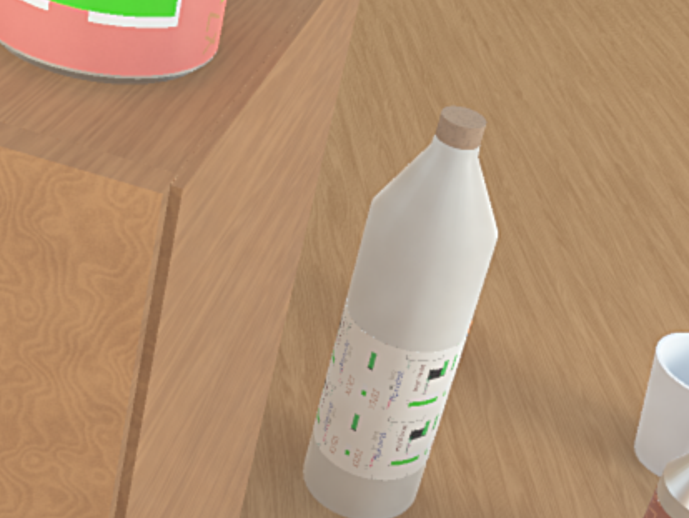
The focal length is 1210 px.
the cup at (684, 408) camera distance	95.8 cm
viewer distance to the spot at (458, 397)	104.3 cm
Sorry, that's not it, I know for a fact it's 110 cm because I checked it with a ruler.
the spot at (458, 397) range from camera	110 cm
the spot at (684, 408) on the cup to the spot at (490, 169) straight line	54.9 cm
